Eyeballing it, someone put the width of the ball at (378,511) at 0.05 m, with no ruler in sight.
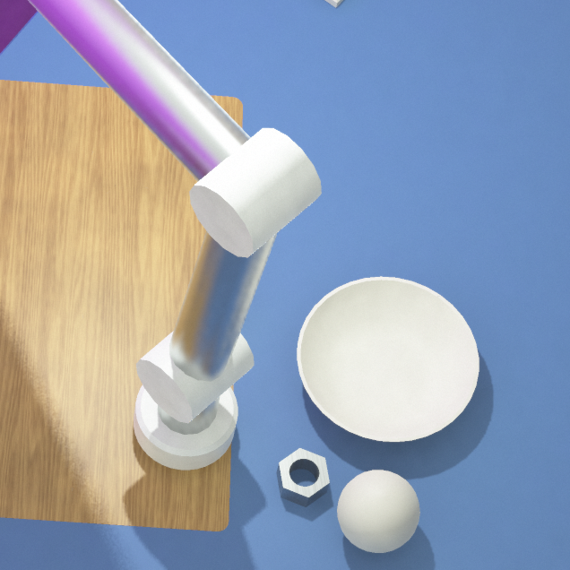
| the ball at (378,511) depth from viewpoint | 2.65 m. |
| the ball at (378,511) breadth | 0.06 m. |
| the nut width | 0.04 m. |
